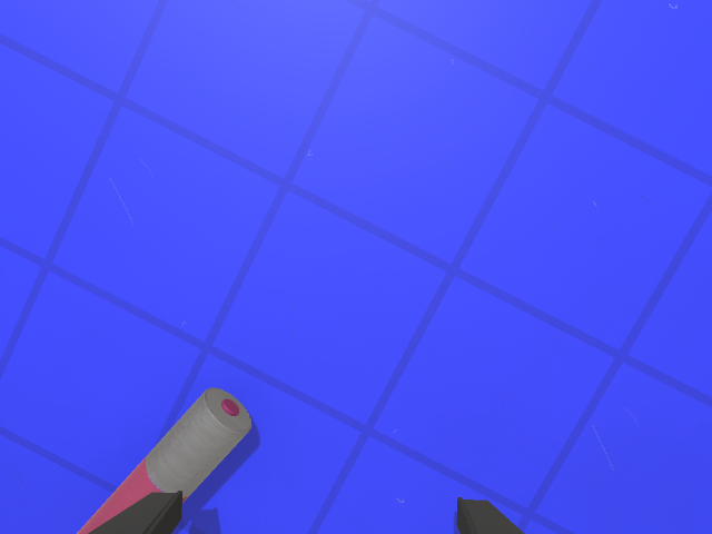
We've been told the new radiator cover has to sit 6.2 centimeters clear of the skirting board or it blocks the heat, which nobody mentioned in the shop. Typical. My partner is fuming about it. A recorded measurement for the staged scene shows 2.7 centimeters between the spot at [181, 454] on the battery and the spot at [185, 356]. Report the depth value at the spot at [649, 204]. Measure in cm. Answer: 13
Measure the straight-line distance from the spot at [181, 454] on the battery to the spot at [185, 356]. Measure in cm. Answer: 2.7
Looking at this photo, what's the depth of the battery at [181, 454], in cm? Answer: 12.6
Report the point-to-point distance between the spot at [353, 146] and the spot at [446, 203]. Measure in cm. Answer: 3
